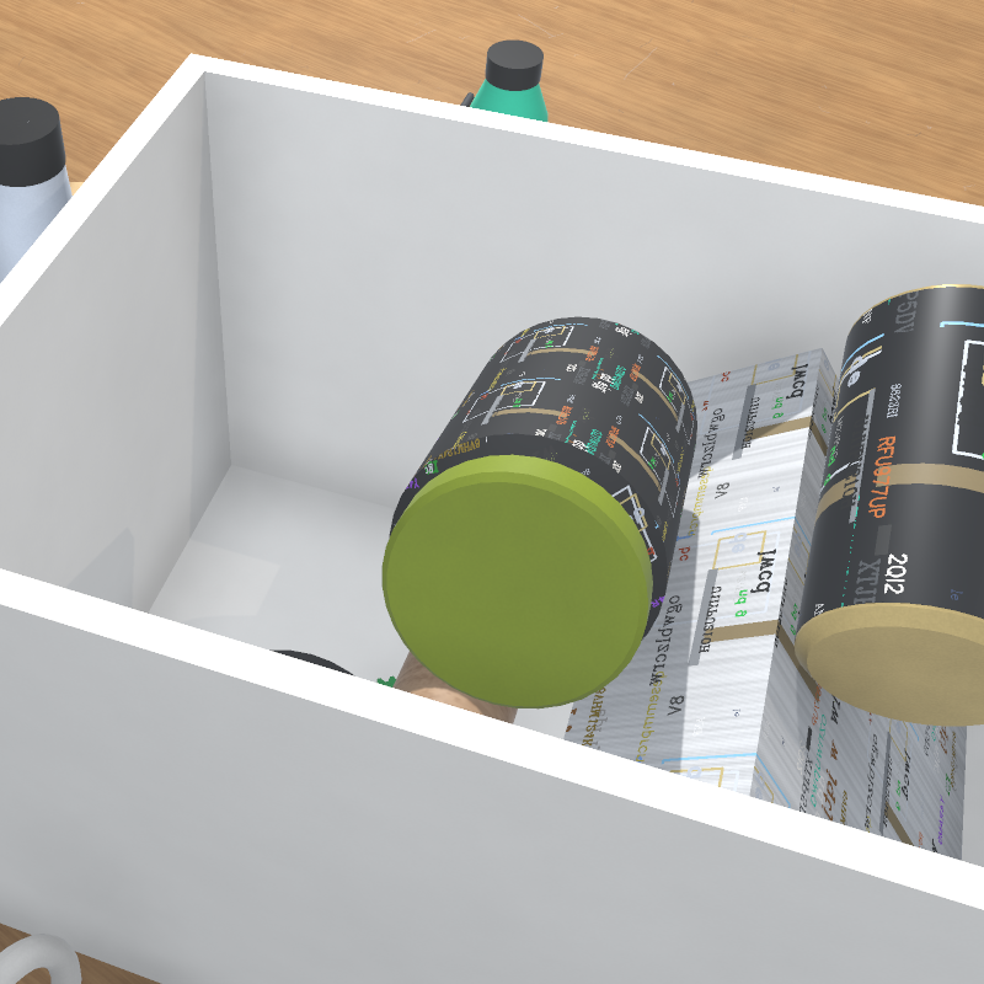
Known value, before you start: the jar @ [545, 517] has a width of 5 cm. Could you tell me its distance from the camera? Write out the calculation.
Physical size = 5.0 cm, as given
Opposite edges: (438, 440), (666, 588)
Size in pixels = sqrt((666 - 438)**2 + (588 - 440)**2) = 272 px
Focal length ~ 1320 px
Depth = focal length * physical size / size in pixels = 1320 * 5.0 / 272 = 24.3 cm
